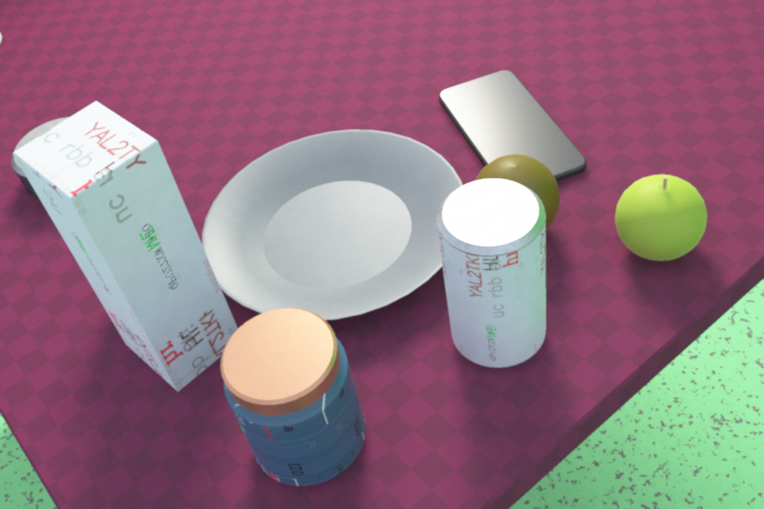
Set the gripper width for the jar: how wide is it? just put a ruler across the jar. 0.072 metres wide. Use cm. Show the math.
Actual span ≈ 7.2 cm (as stated)
No estimate is needed, so the answer is 7.2 cm.
